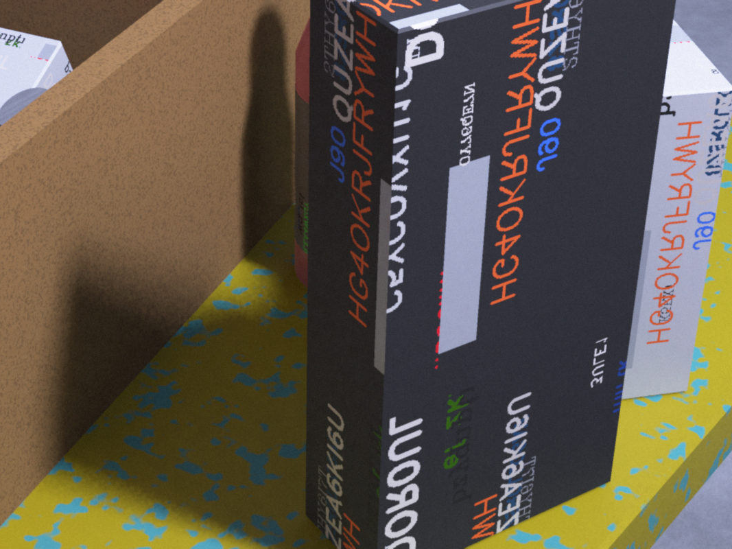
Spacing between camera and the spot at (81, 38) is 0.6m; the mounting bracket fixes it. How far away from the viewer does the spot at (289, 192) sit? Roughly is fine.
0.59m.
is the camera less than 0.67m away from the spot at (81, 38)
Yes.
